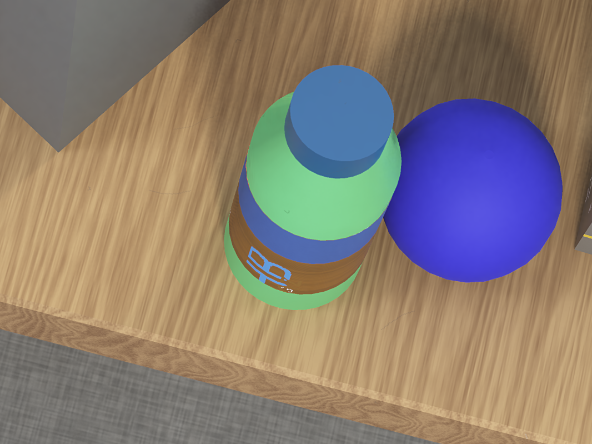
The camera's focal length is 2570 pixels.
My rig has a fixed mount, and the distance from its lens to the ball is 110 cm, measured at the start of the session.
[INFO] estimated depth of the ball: 110 cm
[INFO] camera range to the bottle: 104.4 cm
